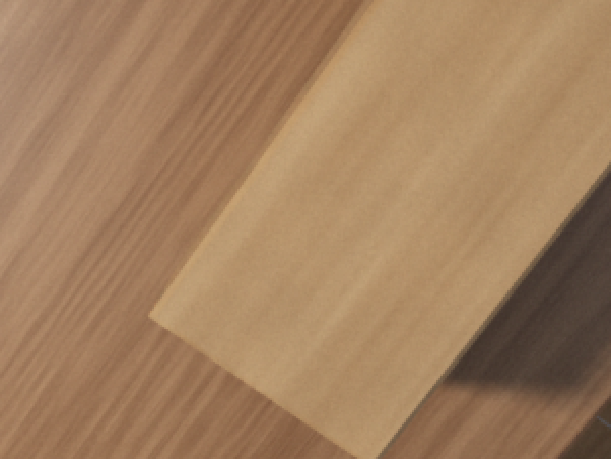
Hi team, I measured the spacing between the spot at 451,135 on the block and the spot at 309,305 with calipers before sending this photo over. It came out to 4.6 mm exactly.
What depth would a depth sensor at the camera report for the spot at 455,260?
About 26.1 cm
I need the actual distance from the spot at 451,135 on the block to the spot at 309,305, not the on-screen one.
That 4.6 mm doesn't fit this picture. I'd estimate 4.6 cm.
